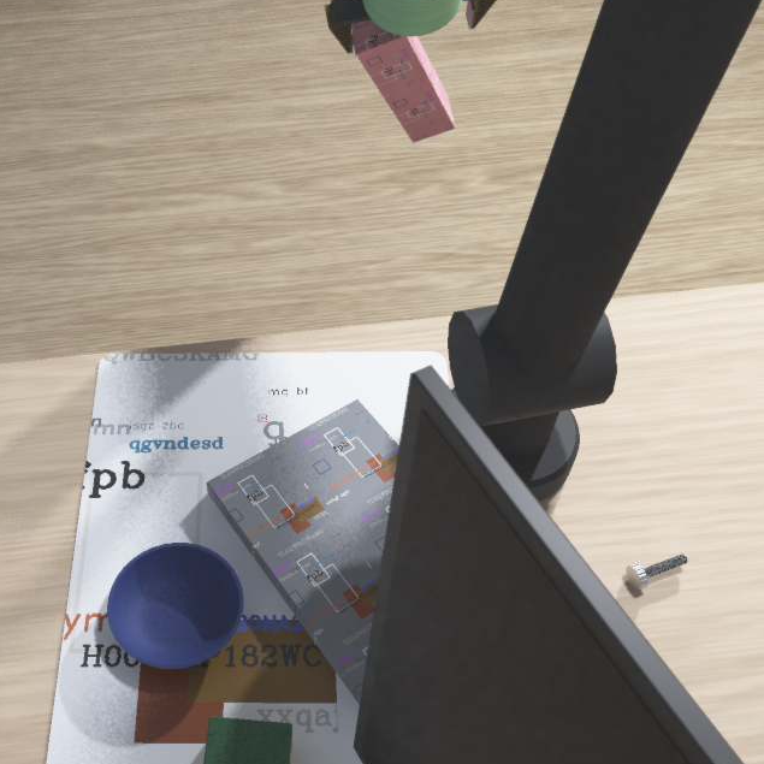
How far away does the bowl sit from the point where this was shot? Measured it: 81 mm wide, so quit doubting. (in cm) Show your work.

True size = 8.1 cm (given)
Endpoints: (107, 605), (242, 605)
Size in pixels = 242 - 107 = 135 px
Focal length: about 1020 px
Distance = focal length * true size / size in pixels = 1020 * 8.1 / 135 = 61.2 cm
